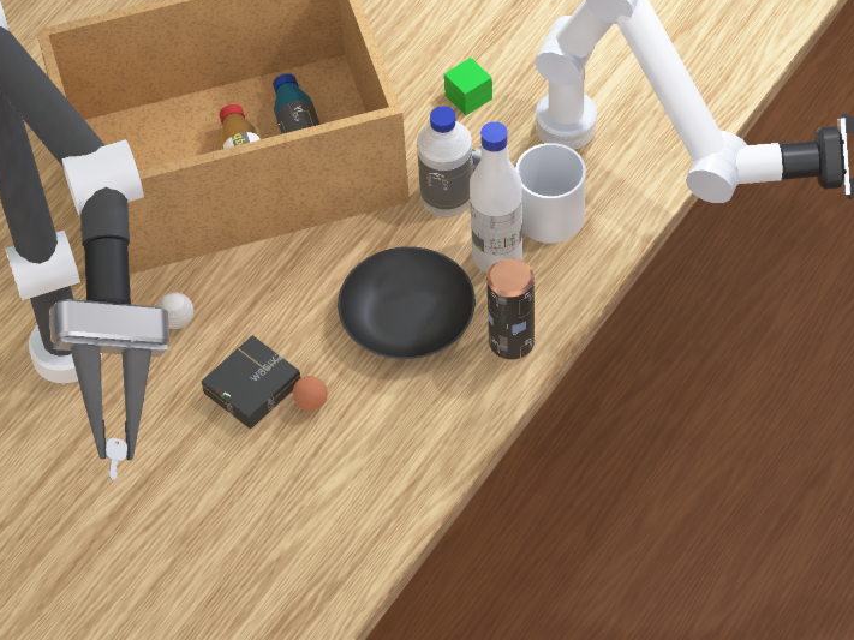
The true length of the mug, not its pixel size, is 0.4 ft.
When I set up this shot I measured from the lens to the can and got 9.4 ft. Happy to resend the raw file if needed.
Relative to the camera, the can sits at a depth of 9.4 ft.
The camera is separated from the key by 8.1 ft.
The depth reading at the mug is 10.1 ft.
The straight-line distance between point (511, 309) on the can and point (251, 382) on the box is 1 ft.
